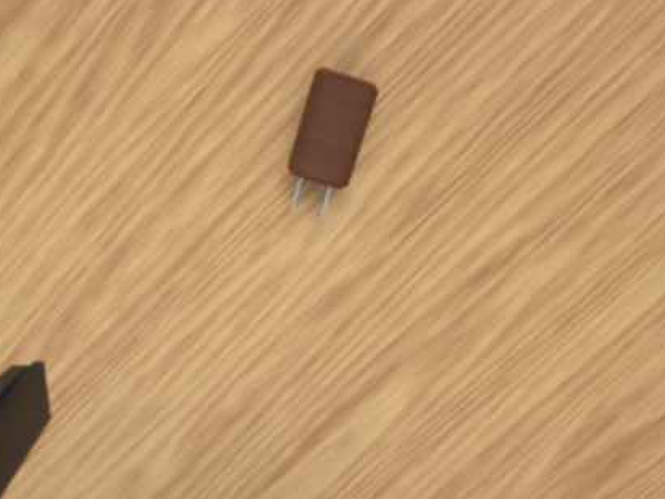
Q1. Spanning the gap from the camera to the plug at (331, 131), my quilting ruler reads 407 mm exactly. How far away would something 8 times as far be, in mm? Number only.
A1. 3256

